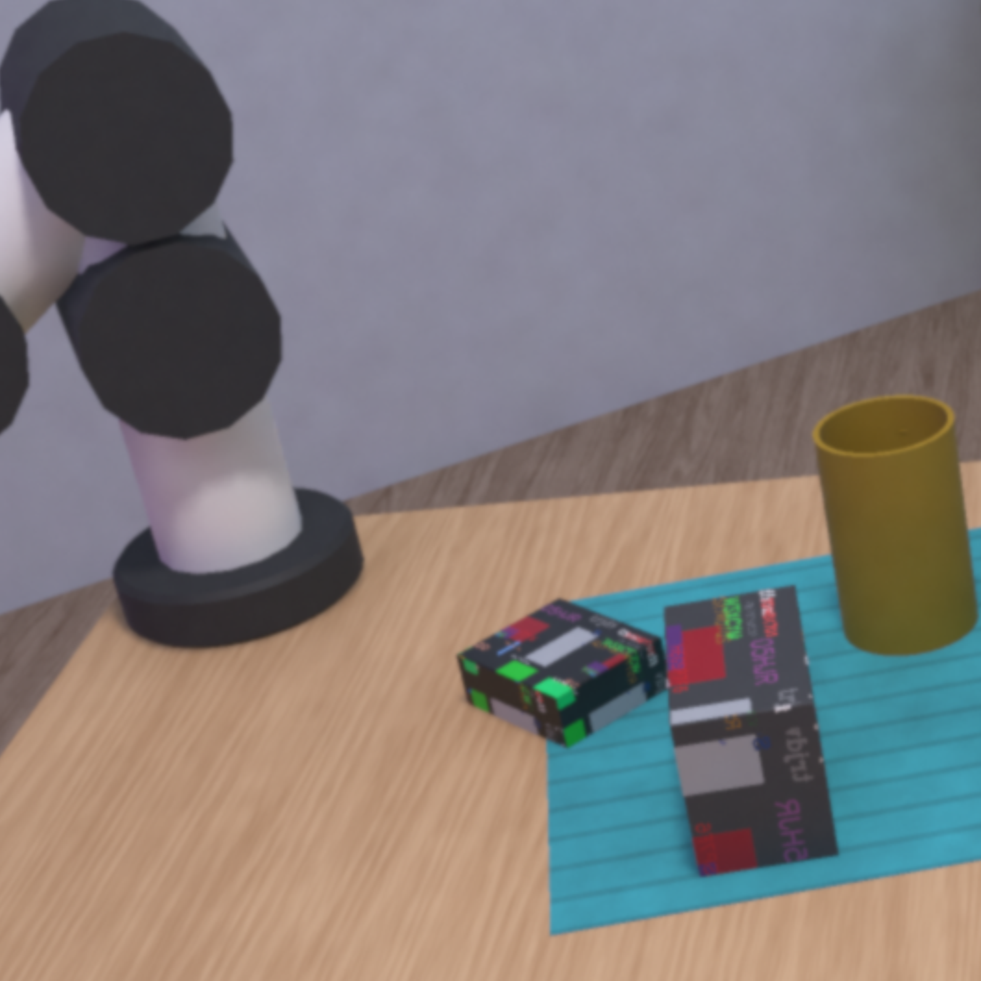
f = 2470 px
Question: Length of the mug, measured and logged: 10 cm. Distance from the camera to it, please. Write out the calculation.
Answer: Actual size = 10.0 cm, as given
Edge pixels: (880, 399), (911, 654)
Size in the image = √((911 - 880)² + (654 - 399)²) = 257 px
Distance from the camera = focal length × actual size / size in the image = 2470 × 10.0 / 257 = 96.1 cm
